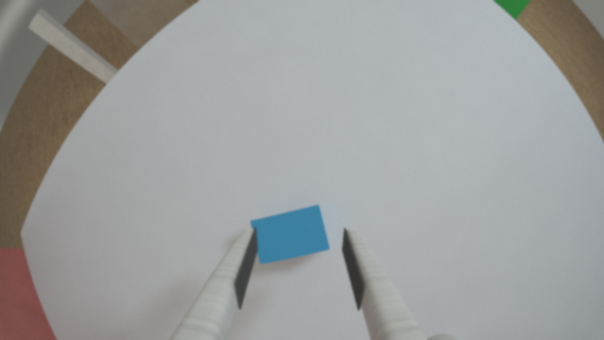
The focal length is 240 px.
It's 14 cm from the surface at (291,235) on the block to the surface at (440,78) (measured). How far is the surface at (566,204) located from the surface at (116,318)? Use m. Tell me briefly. 0.375 m
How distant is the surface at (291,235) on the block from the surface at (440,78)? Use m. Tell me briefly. 0.14 m
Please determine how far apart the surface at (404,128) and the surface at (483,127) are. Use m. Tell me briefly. Straight line: 0.061 m.
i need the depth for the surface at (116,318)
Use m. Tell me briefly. 0.127 m from the camera.
